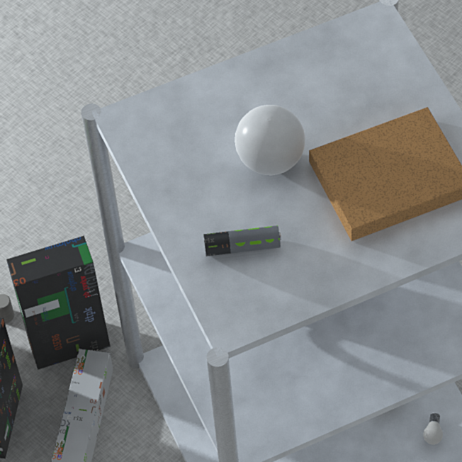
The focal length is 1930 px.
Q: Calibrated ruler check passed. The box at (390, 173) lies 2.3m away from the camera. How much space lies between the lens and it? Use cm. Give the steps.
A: Distance from the camera = 230.0 cm (given)
There's nothing to calculate: the depth is 230.0 cm.
